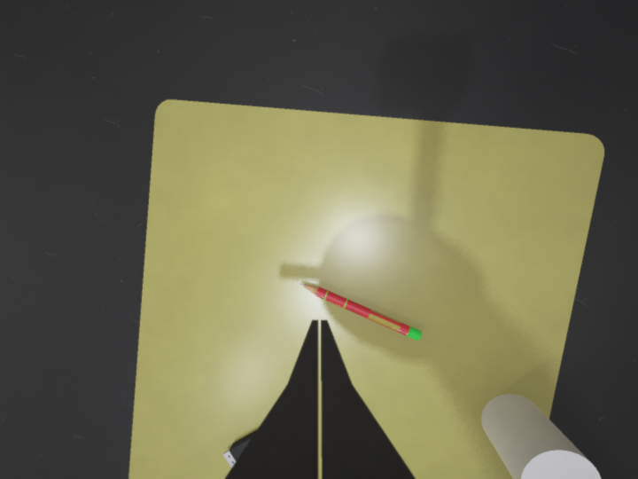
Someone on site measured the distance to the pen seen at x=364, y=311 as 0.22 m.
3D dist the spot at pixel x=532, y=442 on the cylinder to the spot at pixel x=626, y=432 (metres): 0.104
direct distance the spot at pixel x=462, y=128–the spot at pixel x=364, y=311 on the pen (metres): 0.155
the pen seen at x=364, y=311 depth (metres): 0.22
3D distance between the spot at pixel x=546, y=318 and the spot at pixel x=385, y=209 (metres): 0.143
